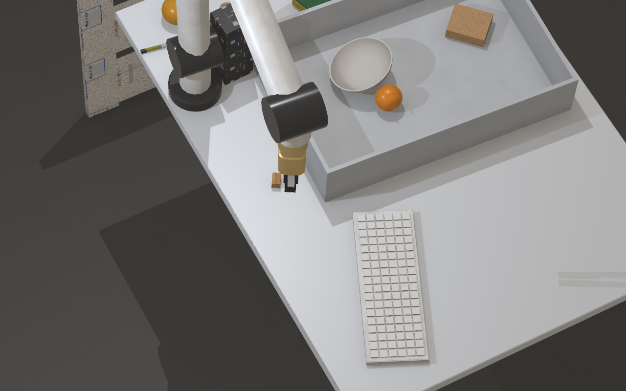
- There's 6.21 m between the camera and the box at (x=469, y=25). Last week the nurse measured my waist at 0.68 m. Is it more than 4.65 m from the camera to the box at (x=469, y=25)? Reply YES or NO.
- YES
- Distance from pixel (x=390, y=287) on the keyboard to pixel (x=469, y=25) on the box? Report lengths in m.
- It comes to 0.84 m.
